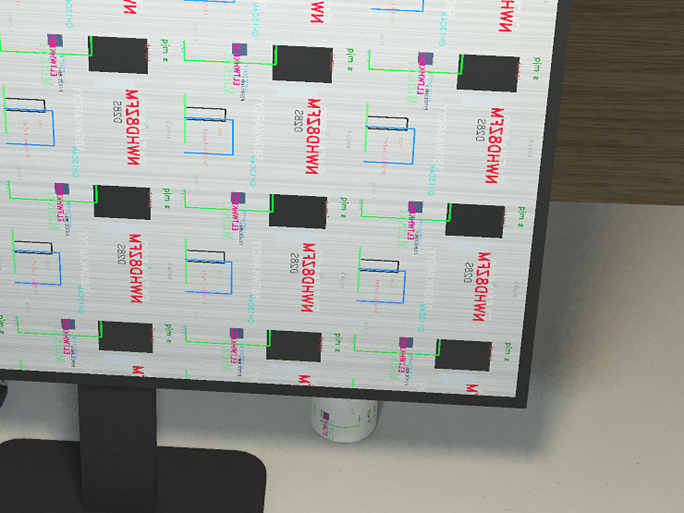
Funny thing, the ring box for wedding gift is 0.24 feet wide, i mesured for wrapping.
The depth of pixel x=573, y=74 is 12.3 feet.
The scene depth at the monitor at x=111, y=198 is 5.4 feet.
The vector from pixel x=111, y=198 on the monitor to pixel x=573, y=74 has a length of 7.2 feet.
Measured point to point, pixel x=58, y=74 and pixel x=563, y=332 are 2 feet apart.
